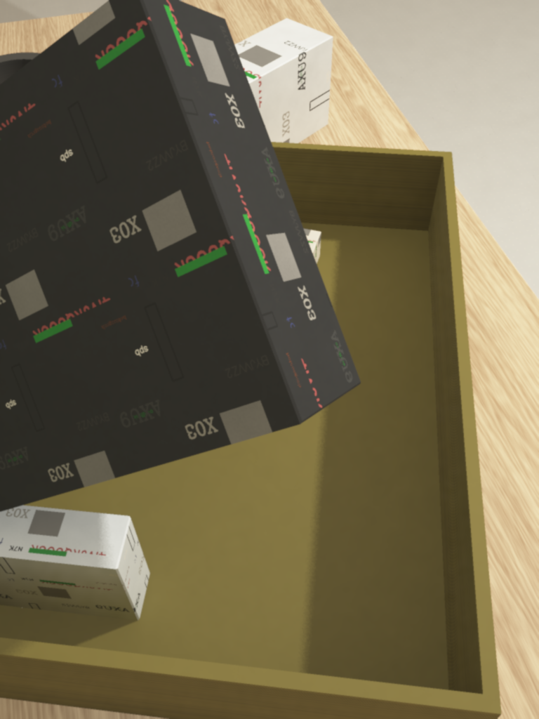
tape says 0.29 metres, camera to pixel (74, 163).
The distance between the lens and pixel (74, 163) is 0.29 metres.
